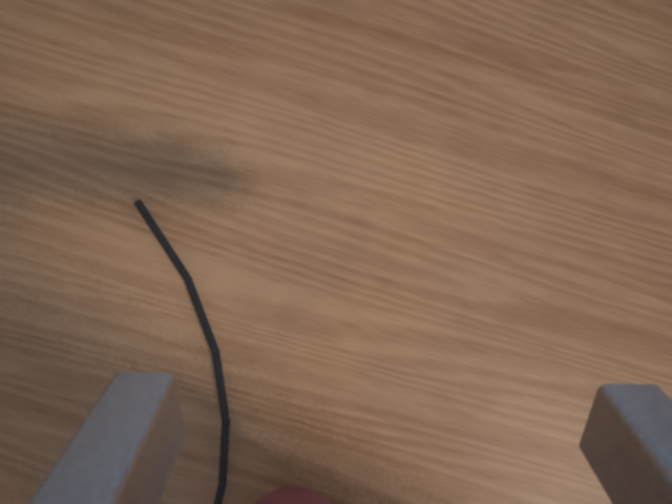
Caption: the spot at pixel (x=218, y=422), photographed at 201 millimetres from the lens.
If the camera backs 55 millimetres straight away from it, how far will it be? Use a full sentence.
That would be 256 millimetres.
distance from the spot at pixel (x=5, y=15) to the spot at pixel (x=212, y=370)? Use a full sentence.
A straight line from the spot at pixel (x=5, y=15) to the spot at pixel (x=212, y=370) would be 187 millimetres long.
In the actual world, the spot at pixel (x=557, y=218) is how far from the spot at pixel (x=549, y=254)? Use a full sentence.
A string stretched from the spot at pixel (x=557, y=218) to the spot at pixel (x=549, y=254) would measure 17 millimetres.
